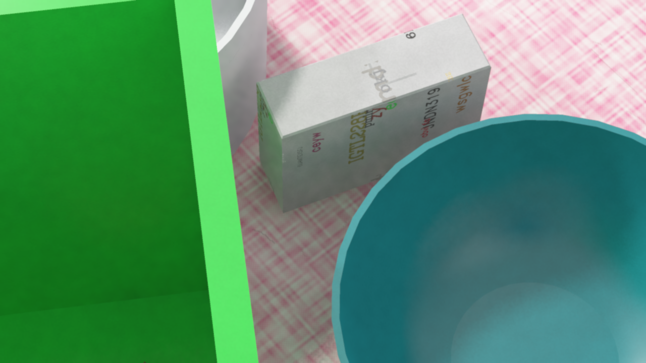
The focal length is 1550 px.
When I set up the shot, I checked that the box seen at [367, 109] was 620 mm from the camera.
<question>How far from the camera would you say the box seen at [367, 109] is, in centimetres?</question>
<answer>62cm</answer>
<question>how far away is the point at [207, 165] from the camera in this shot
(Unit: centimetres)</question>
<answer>43.4cm</answer>
